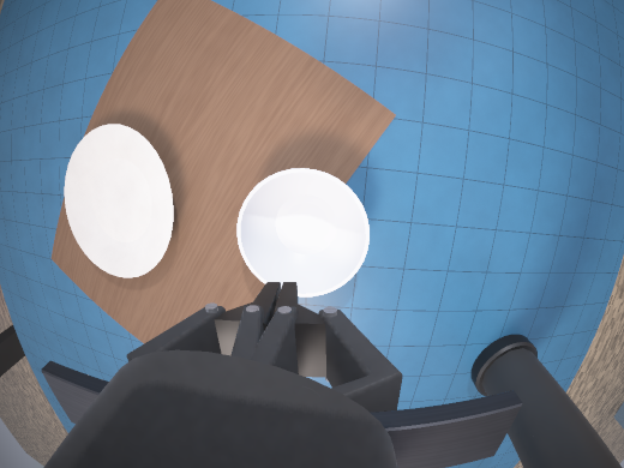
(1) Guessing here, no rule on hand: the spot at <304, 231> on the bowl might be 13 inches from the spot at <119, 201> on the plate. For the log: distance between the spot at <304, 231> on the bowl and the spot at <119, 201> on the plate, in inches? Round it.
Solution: 8 inches
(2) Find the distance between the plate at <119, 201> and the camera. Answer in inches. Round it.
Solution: 11 inches
